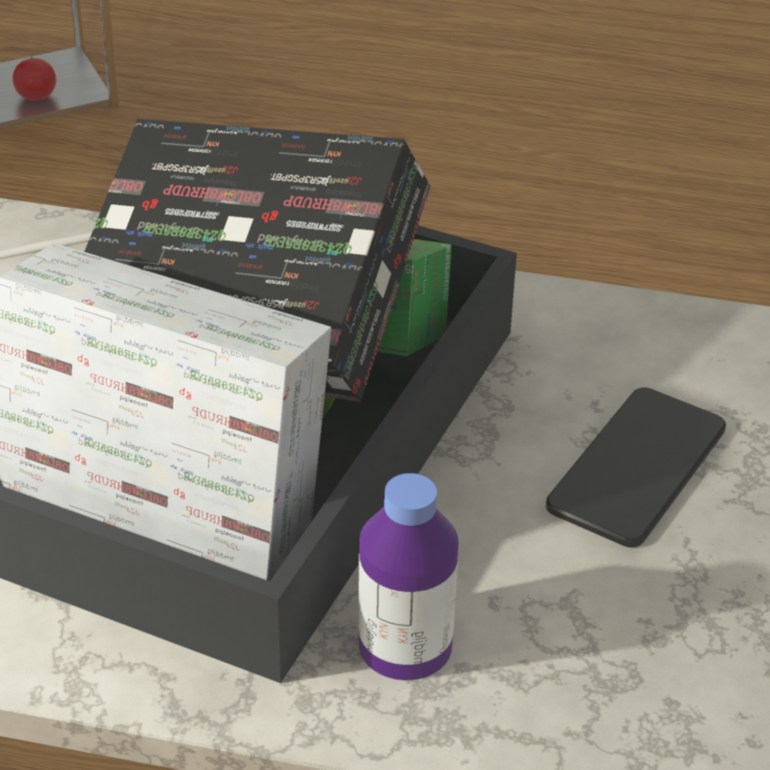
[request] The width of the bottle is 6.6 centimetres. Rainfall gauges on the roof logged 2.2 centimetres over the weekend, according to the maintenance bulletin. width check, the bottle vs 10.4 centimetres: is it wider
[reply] No
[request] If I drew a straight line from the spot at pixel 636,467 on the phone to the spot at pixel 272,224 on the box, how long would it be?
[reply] 34.2 centimetres
